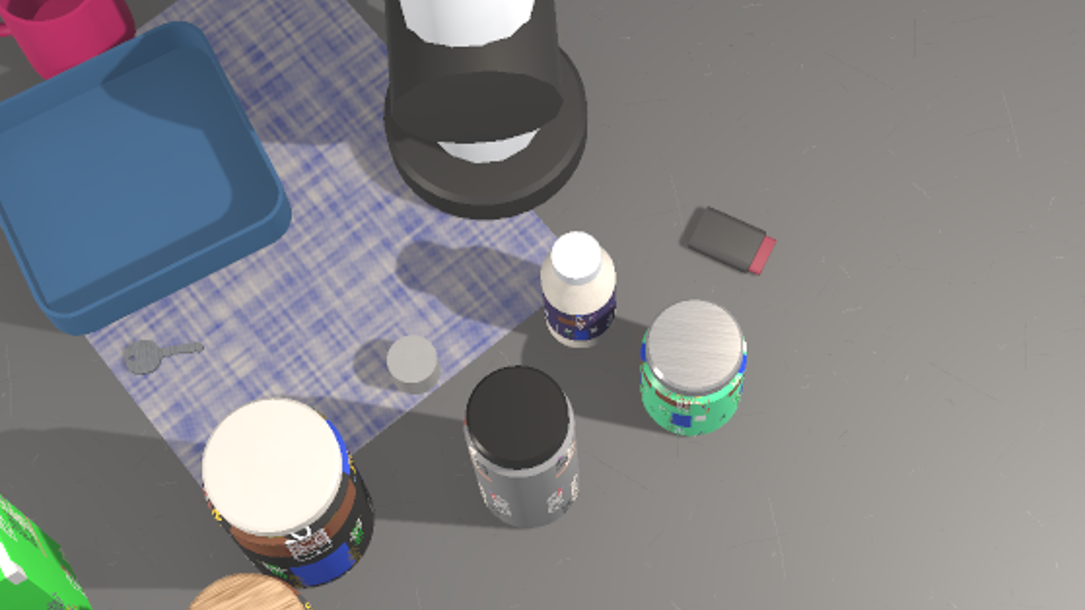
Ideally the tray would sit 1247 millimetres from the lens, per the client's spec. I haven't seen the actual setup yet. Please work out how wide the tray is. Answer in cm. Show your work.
Depth ≈ 141.4 cm
Edges: (6, 237), (248, 116)
Size in the image = √((248 - 6)² + (237 - 116)²) = 271 px
Focal length ≈ 2100 px
Actual size = depth × size in the image / focal length = 141.4 × 271 / 2100 = 18.2 cm
